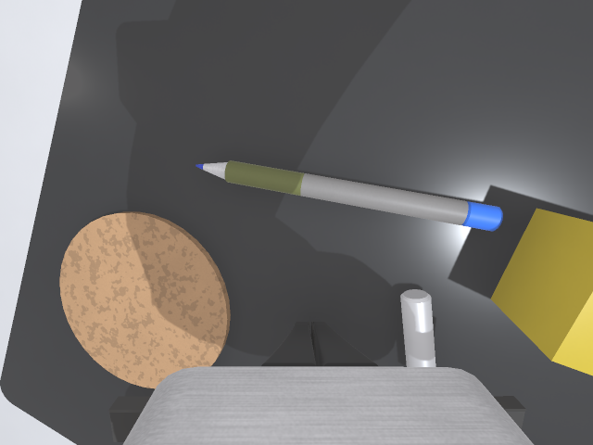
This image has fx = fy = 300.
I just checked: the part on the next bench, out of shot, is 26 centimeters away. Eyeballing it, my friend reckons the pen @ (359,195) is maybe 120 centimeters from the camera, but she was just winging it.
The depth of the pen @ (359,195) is 12 centimeters.
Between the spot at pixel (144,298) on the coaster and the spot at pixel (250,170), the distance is 9.2 centimeters.
